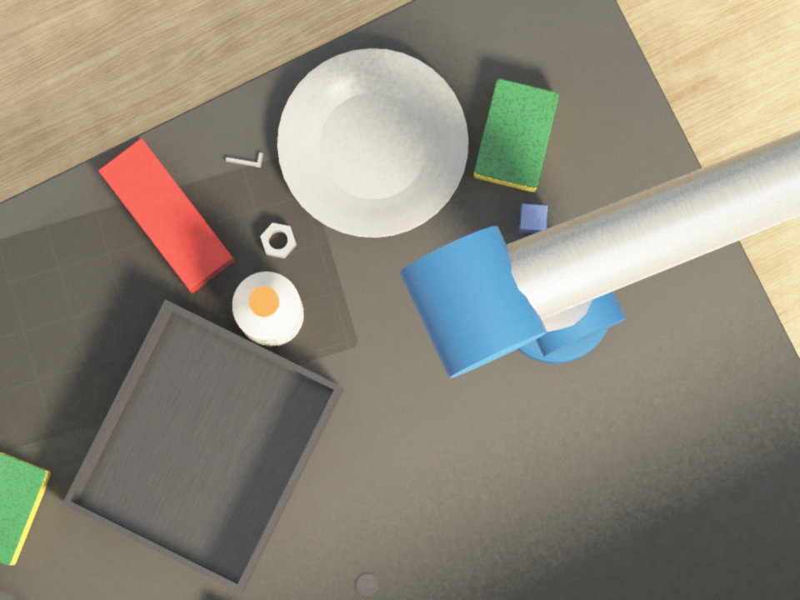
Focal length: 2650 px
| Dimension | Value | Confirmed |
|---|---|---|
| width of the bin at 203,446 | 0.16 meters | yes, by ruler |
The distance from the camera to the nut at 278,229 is 2.16 meters.
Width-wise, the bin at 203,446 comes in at 0.16 meters.
